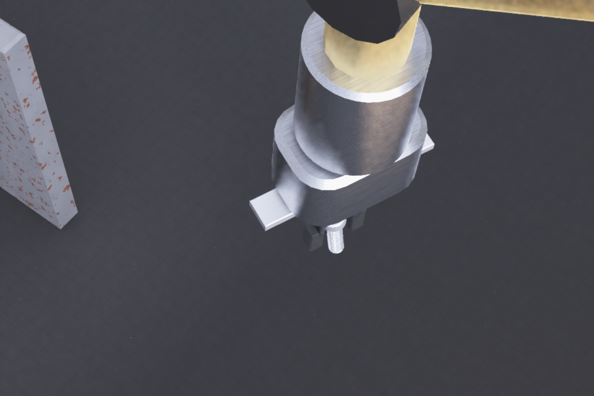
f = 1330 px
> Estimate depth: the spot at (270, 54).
2.01 m
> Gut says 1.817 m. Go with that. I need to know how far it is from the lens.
2.01 m
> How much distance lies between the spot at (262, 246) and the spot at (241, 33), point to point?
0.378 m
